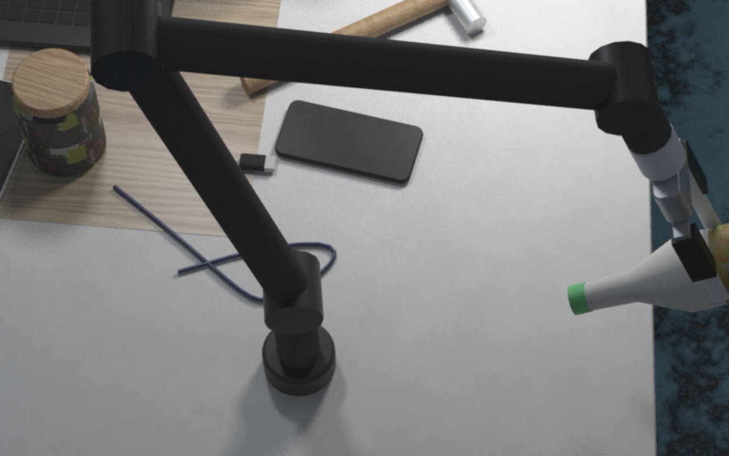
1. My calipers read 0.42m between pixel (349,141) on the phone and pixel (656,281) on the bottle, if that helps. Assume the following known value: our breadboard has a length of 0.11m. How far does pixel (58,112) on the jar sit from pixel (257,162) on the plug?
0.23m
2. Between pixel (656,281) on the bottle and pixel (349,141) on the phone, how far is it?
0.42m
